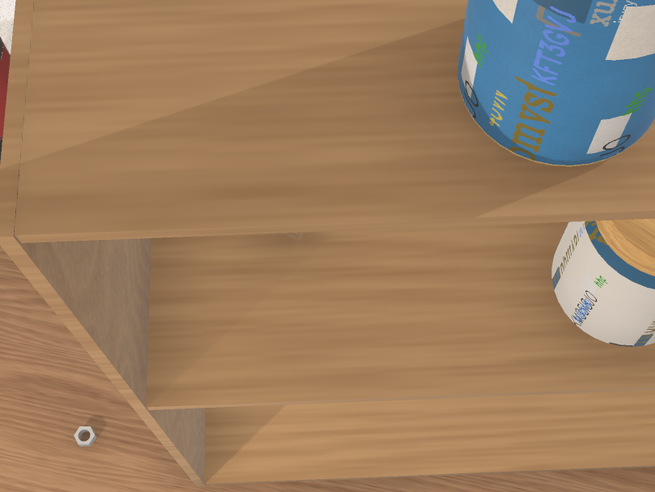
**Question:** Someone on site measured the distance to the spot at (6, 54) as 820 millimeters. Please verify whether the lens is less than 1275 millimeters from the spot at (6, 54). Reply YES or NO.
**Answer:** YES.

